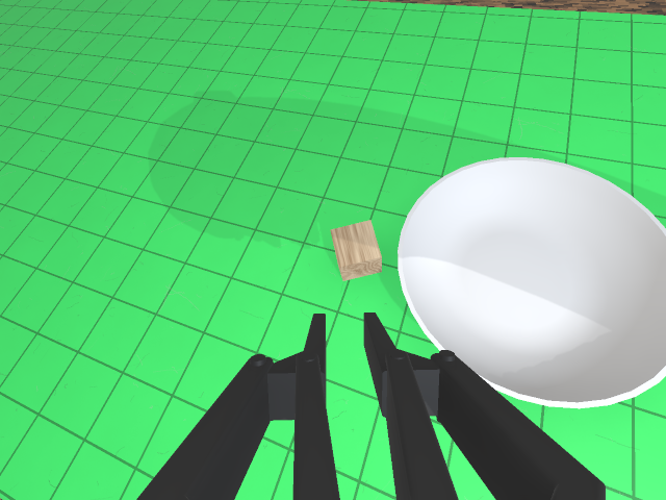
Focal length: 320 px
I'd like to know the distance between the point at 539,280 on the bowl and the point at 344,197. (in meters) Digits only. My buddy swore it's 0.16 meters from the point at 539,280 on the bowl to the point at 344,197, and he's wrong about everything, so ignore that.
0.17
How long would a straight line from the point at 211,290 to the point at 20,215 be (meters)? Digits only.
0.25
